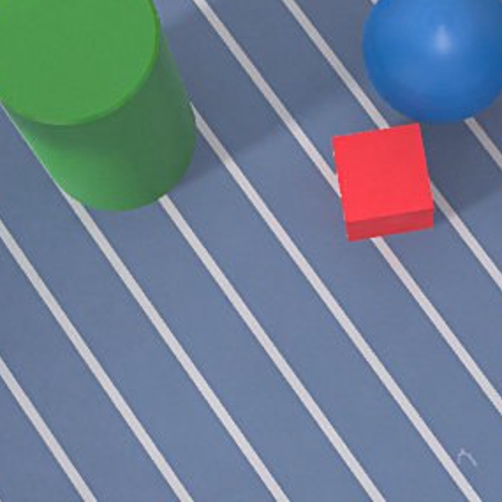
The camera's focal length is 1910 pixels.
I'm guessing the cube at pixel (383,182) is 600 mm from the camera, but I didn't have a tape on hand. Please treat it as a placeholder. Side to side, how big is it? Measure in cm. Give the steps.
Depth: about 47.6 cm
Endpoints: (341, 189), (426, 175)
Size in the image = sqrt((426 - 341)^2 + (189 - 175)^2) = 86 px
True size = depth * size in the image / focal length = 47.6 * 86 / 1910 = 2.1 cm
